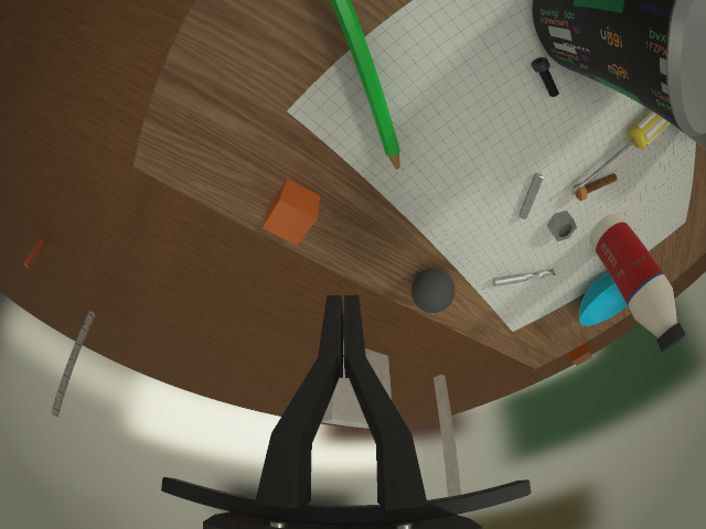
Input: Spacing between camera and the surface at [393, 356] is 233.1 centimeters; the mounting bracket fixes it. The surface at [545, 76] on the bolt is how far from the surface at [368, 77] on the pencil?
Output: about 11.6 centimeters
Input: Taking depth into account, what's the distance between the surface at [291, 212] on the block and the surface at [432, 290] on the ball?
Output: about 13.9 centimeters
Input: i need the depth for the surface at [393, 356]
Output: 233.1 centimeters
